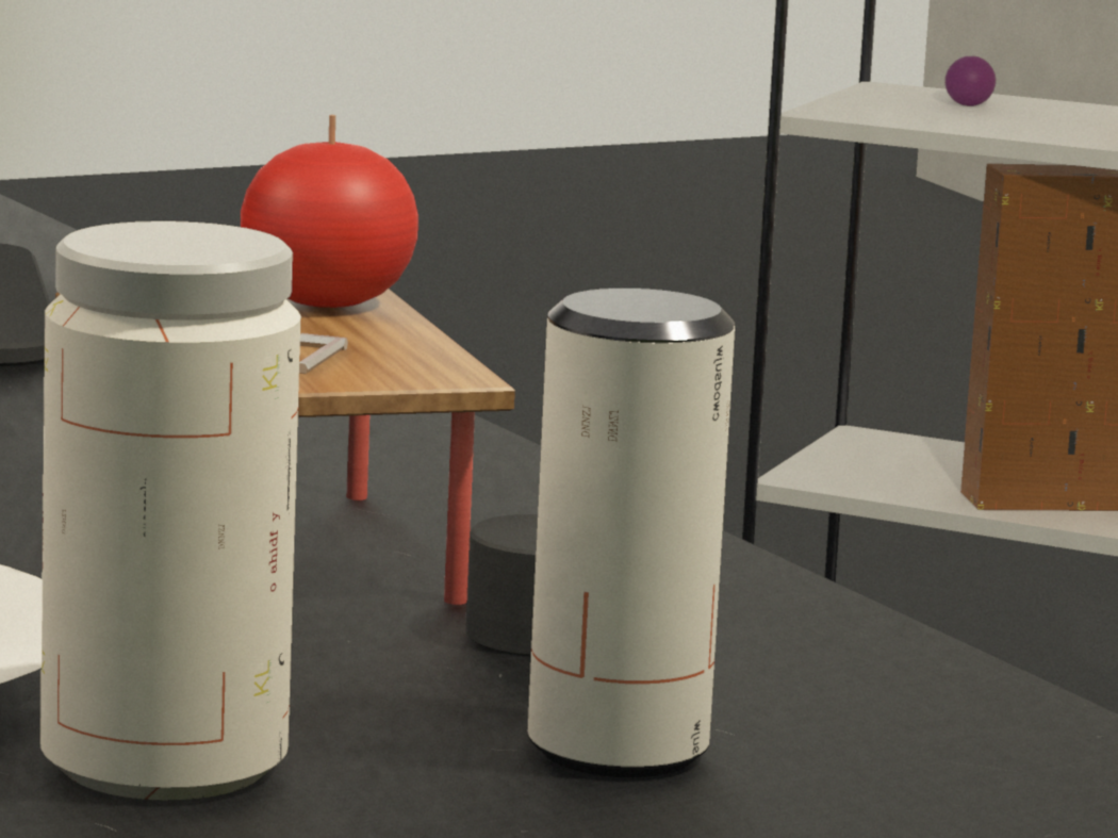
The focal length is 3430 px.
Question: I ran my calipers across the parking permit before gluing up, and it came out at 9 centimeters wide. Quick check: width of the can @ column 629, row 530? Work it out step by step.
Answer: Distance from the camera: about 97.8 cm
Edge pixels: (538, 527), (721, 538)
Size in the image = sqrt((721 - 538)^2 + (538 - 527)^2) = 183 px
Actual size = distance from the camera * size in the image / focal length = 97.8 * 183 / 3430 = 5.2 cm
